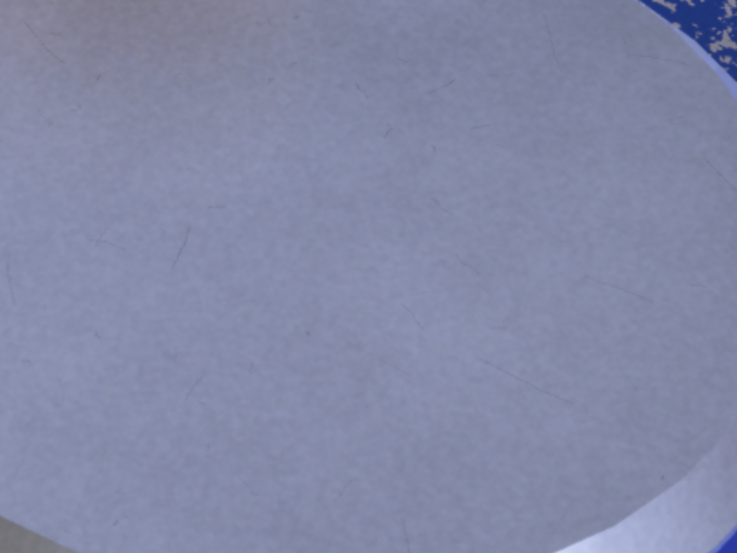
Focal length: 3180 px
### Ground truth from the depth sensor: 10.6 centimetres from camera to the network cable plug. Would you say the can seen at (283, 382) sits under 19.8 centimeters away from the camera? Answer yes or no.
No

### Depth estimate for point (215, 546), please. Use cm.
22.4

